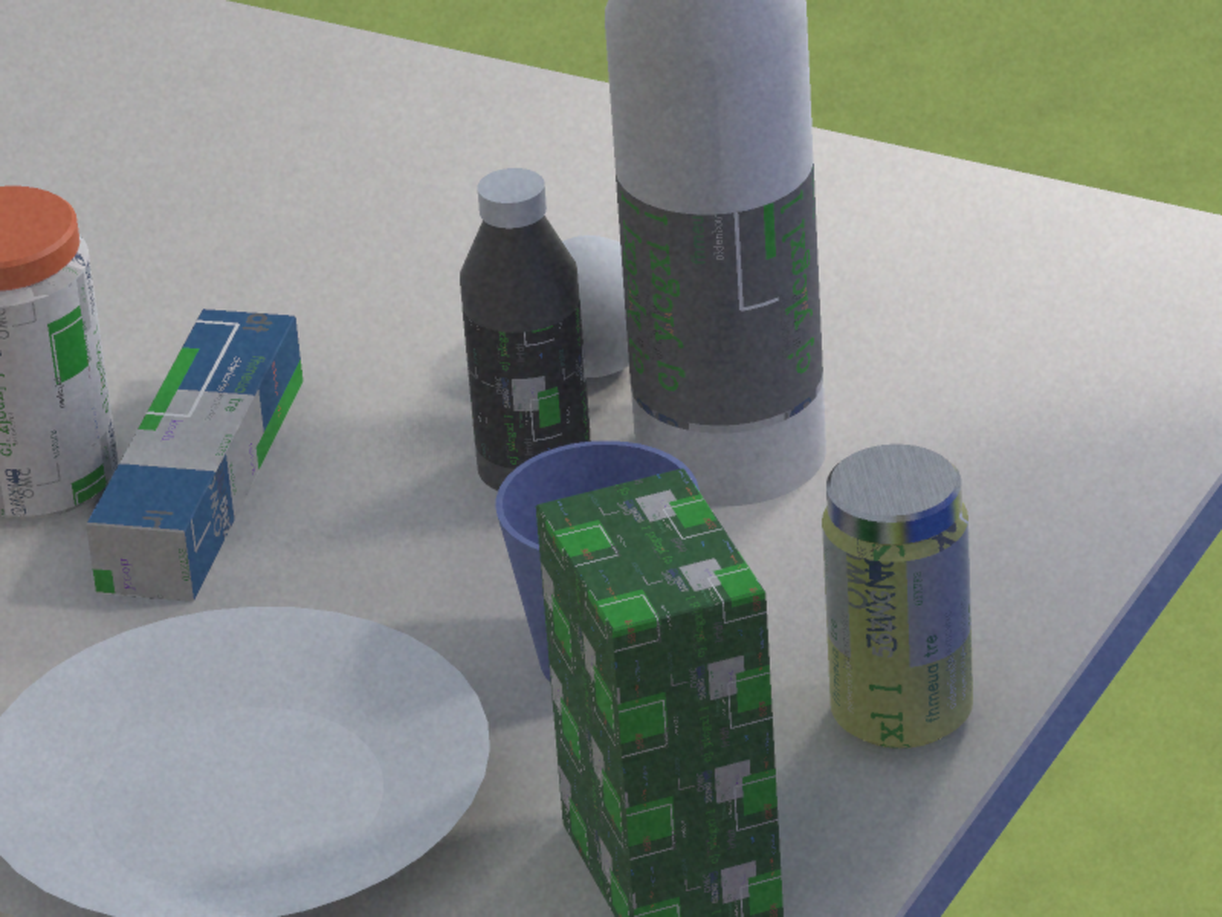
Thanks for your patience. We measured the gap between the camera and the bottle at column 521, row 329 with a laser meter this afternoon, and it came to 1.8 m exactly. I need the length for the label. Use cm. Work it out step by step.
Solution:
Depth ≈ 180.0 cm (your figure)
Edge pixels: (508, 168), (534, 456)
Size in pixels = √((534 - 508)² + (456 - 168)²) = 289 px
Focal length ≈ 4910 px
True size = depth × size in pixels / focal length = 180.0 × 289 / 4910 = 10.6 cm
